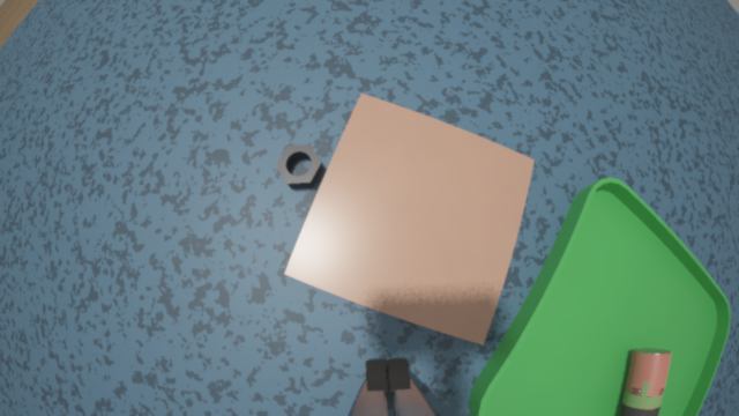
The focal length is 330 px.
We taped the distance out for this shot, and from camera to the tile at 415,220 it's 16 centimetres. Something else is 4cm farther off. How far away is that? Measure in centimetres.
20

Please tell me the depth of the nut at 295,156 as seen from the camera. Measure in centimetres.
16.3

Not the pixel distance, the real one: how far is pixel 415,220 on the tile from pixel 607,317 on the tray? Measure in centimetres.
13

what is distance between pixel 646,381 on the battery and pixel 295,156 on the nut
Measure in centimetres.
23.4

